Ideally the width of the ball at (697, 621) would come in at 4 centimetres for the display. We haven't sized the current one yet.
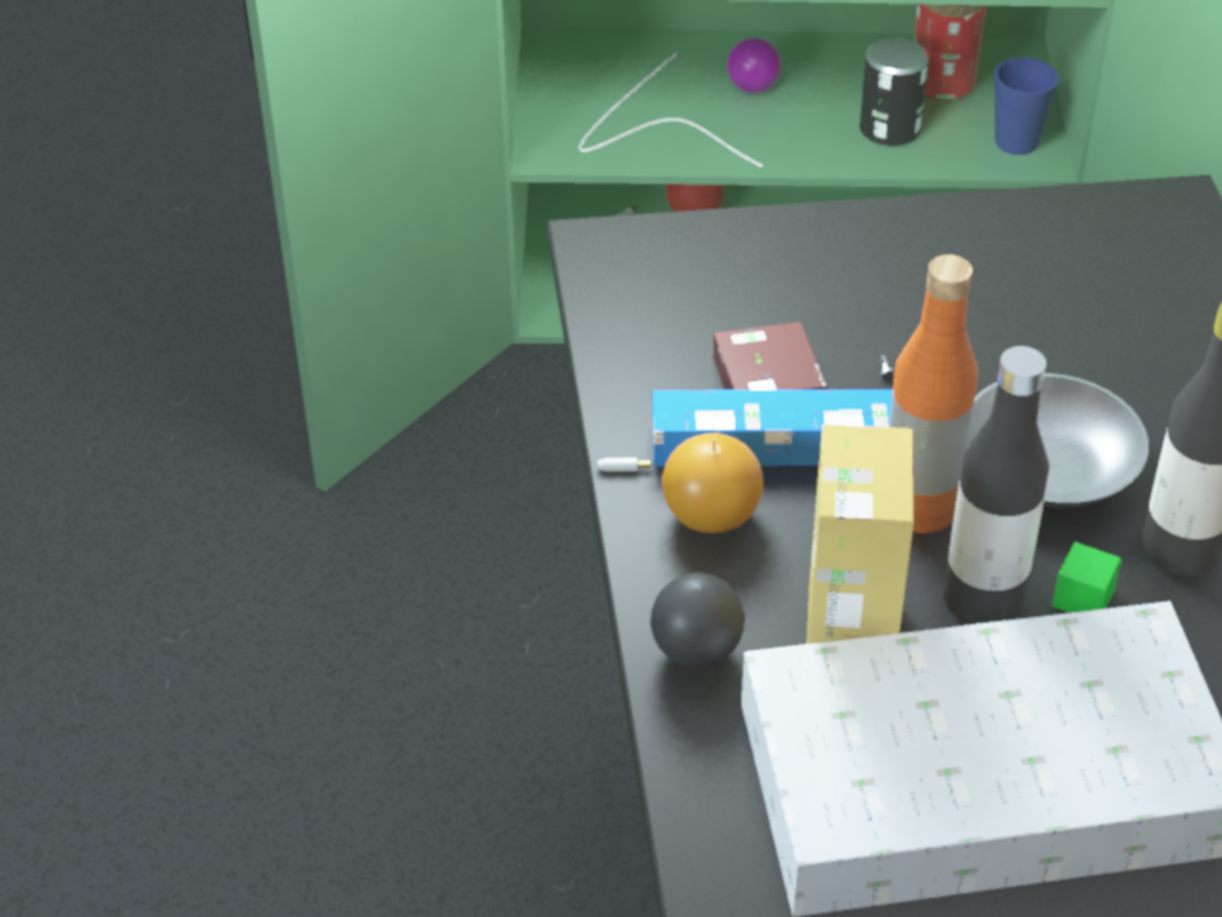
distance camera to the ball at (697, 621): 152 centimetres.
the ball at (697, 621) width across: 6 centimetres.
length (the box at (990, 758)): 31 centimetres.
